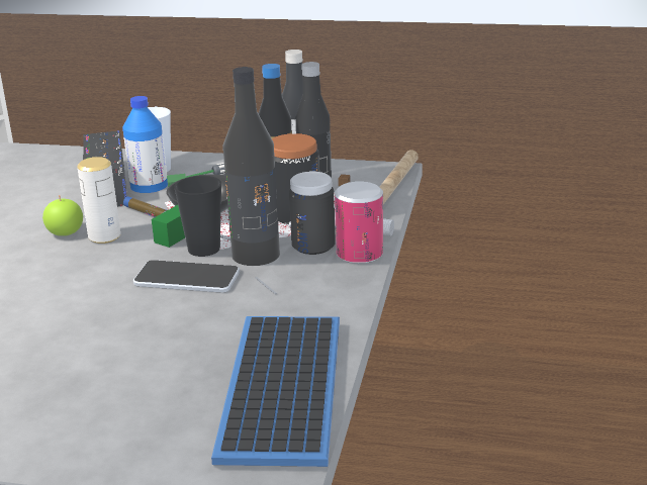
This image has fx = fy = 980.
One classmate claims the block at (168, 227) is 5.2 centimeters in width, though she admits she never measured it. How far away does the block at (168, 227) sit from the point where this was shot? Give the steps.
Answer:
Actual span ~ 4.7 cm
Edge pixels: (152, 230), (181, 224)
Span in pixels = sqrt((181 - 152)**2 + (230 - 224)**2) = 30 px
Depth = focal length * actual span / span in pixels = 980 * 4.7 / 30 = 153.5 cm
